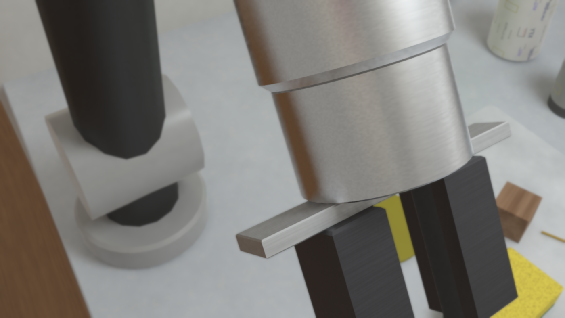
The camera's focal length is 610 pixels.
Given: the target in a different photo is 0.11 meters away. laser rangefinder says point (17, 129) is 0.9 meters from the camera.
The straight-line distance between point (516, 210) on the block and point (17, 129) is 0.69 meters.
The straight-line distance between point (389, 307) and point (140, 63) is 0.33 meters.
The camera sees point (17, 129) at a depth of 0.9 meters.
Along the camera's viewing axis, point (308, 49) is 0.17 meters out.
